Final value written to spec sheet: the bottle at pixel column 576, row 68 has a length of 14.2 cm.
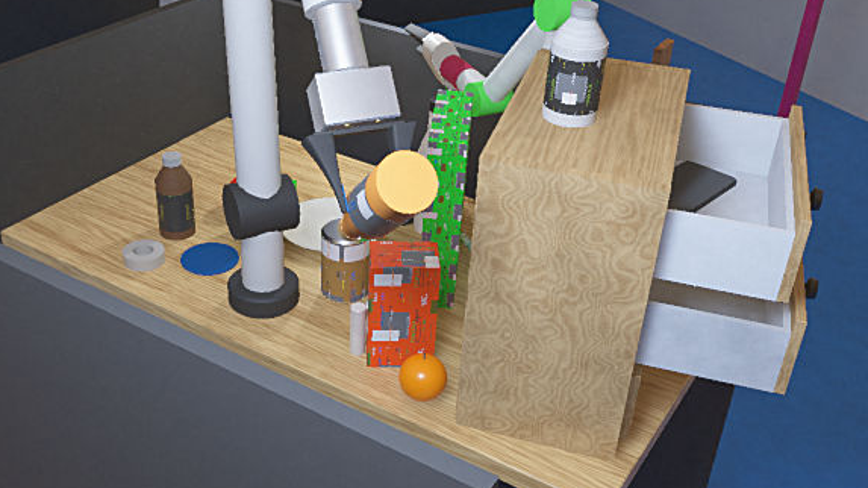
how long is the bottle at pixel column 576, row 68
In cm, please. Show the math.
Physical span = 14.2 cm (given)
So the length is 14.2 cm.
